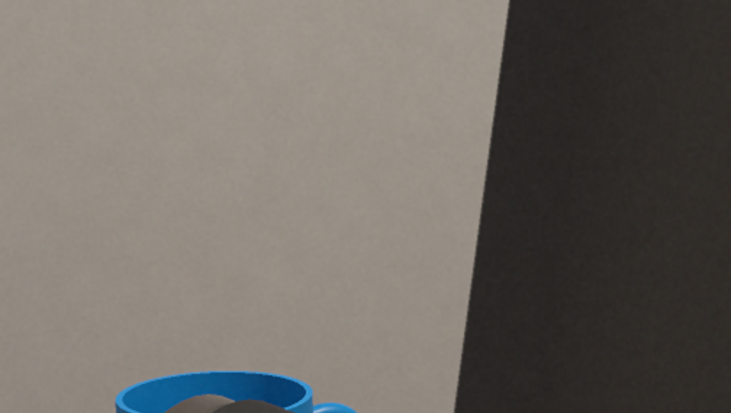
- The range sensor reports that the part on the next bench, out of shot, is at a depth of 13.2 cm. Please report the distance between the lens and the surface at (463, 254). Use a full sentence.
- The scene depth at the surface at (463, 254) is 410.1 cm.
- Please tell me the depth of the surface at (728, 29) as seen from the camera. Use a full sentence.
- The scene depth at the surface at (728, 29) is 46.3 cm.
